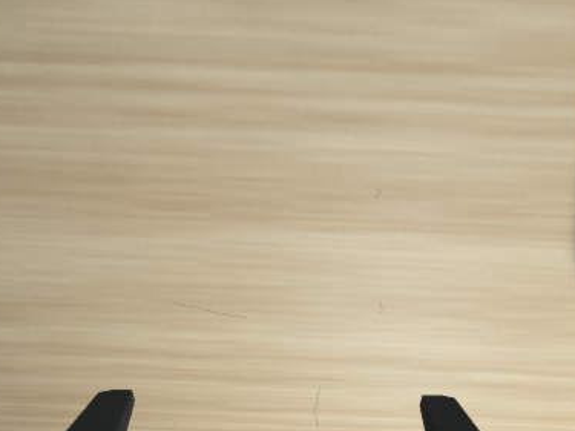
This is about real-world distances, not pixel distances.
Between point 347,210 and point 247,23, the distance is 7.8 cm.
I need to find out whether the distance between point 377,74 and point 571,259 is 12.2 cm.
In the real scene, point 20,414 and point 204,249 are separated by 16 cm, point to point.
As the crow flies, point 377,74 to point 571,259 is 11.9 cm.
